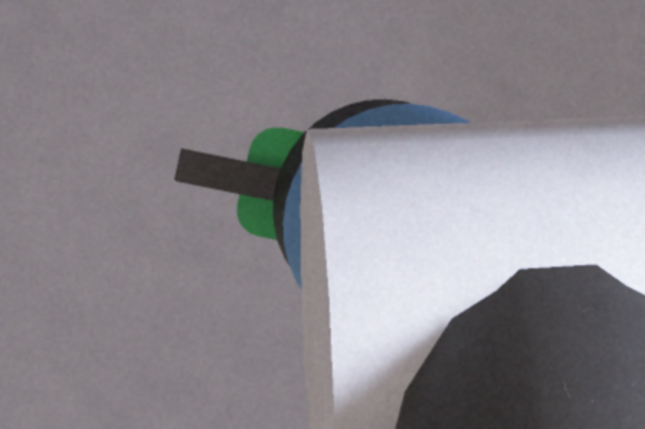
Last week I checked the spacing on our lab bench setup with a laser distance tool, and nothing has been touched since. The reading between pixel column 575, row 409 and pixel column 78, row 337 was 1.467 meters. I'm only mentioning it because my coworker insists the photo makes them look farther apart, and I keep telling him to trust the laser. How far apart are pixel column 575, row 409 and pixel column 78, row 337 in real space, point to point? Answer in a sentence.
Taking depth into account, pixel column 575, row 409 and pixel column 78, row 337 are 1.467 meters apart.
